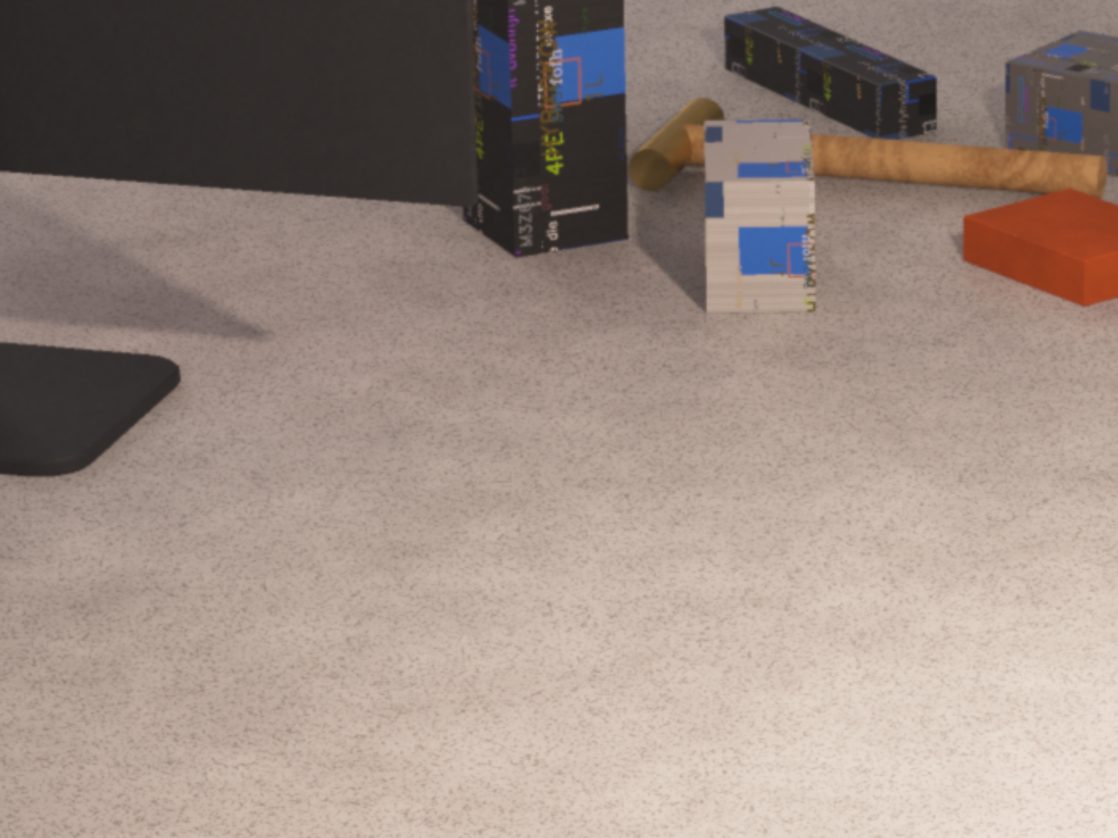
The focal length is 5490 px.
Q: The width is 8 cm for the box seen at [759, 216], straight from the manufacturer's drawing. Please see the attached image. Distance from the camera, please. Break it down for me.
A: Real span = 8.0 cm (from the question)
Endpoints: (705, 217), (813, 216)
Span in pixels = sqrt((813 - 705)**2 + (217 - 216)**2) = 108 px
Depth = focal length * real span / span in pixels = 5490 * 8.0 / 108 = 406.7 cm
